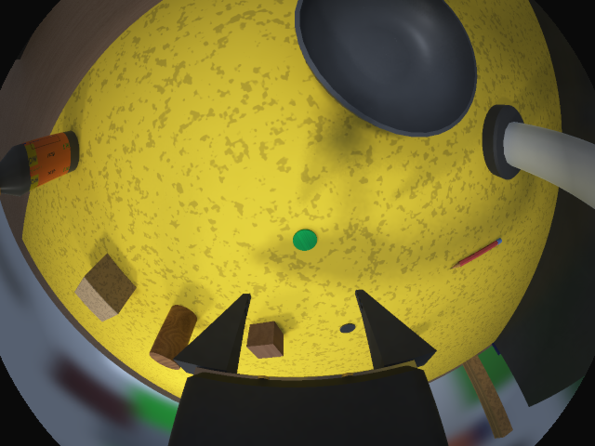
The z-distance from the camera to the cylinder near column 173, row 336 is 7.3 inches.
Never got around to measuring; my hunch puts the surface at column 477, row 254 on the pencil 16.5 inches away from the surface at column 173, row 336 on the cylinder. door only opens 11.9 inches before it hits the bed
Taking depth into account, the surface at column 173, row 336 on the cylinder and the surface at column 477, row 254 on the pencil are 16.3 inches apart.
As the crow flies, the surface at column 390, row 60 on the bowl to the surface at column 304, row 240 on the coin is 7 inches.
